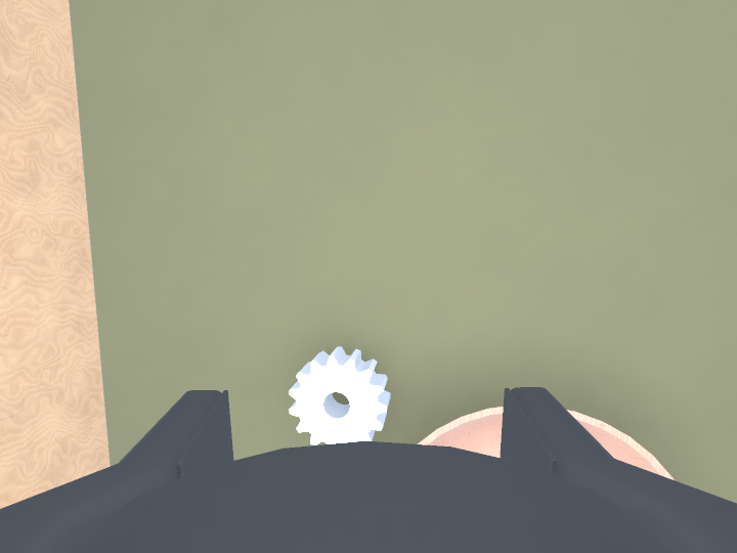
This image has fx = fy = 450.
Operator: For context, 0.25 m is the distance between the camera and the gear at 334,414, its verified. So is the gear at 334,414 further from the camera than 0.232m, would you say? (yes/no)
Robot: yes
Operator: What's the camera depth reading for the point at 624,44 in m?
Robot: ~0.224m
